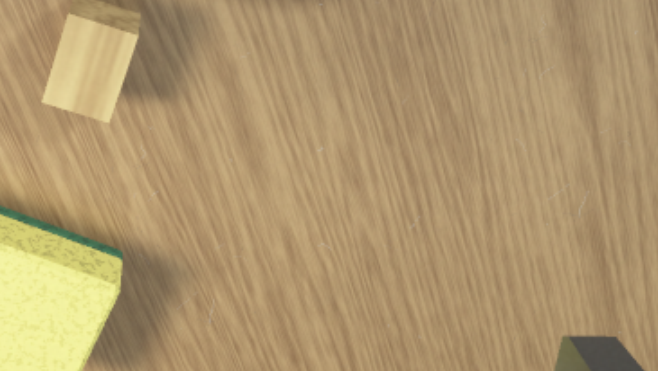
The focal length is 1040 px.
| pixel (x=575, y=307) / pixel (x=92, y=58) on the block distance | 24.5cm |
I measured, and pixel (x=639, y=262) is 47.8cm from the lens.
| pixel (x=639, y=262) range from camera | 47.8cm |
